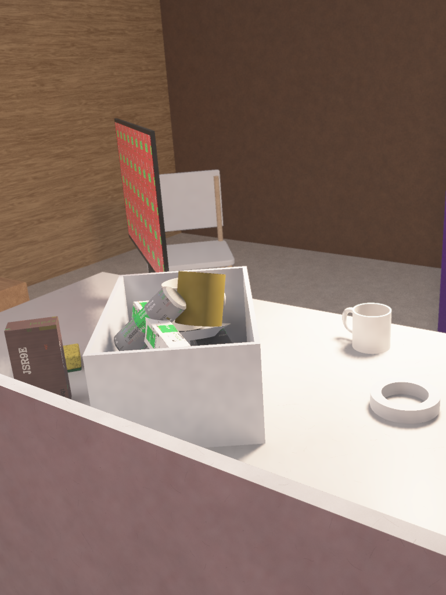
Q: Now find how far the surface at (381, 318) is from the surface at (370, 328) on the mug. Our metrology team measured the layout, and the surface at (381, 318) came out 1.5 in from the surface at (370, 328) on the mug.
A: 1.5 in
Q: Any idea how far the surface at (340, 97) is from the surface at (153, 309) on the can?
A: 181.4 in
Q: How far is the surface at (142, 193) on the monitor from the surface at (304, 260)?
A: 163.7 in
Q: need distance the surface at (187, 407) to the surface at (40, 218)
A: 188 in
